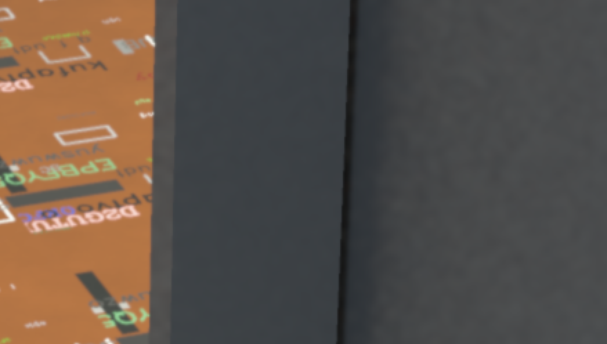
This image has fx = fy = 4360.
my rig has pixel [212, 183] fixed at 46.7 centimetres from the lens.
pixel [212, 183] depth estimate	46.7 centimetres
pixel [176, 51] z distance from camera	46 centimetres
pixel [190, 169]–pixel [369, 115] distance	2.5 centimetres
